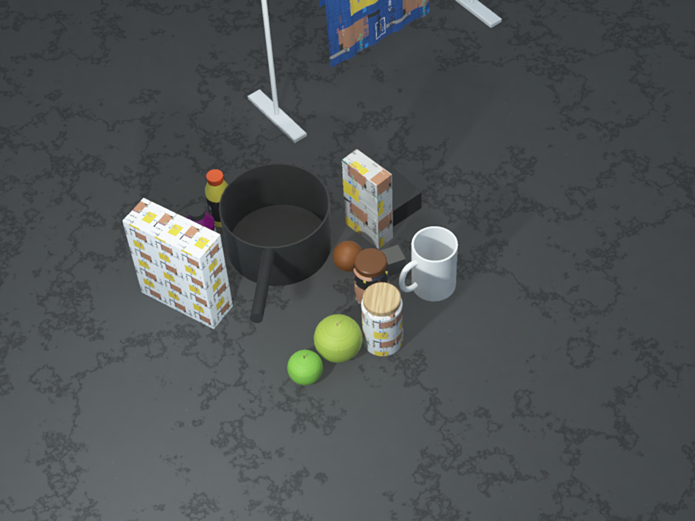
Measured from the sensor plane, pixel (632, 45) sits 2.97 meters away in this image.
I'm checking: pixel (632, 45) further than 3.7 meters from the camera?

no

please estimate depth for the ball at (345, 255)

~2.56 meters

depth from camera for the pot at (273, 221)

~2.69 meters

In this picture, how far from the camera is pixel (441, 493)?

~2.3 meters

